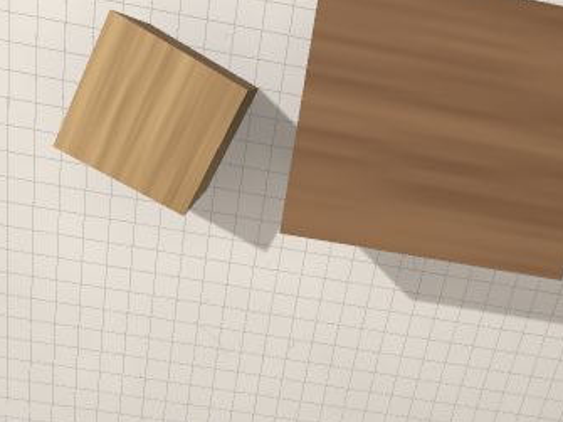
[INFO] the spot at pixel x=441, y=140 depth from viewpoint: 135 millimetres
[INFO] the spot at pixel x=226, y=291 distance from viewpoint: 238 millimetres
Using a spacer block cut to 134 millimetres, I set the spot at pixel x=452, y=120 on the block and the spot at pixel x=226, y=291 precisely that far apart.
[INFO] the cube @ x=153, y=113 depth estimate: 179 millimetres
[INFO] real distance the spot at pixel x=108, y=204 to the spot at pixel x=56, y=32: 64 millimetres
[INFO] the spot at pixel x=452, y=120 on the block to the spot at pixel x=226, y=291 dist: 134 millimetres
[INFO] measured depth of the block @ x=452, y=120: 134 millimetres
